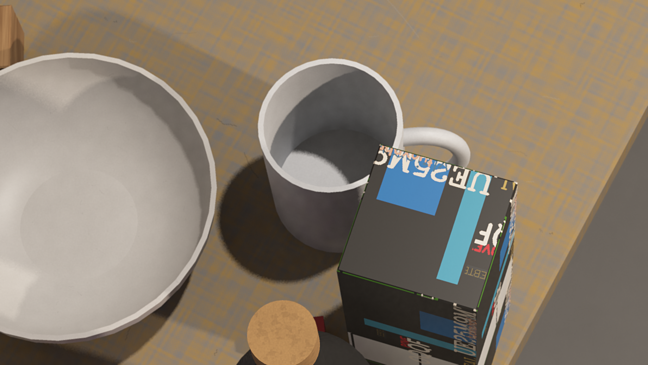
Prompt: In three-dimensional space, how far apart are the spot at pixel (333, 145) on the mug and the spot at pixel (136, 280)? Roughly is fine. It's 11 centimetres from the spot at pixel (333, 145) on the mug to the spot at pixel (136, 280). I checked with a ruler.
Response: The answer is 11 centimetres.

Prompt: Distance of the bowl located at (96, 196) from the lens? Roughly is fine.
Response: The depth is 97 centimetres.

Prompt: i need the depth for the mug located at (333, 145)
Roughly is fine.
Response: The camera is 97 centimetres from the mug located at (333, 145).

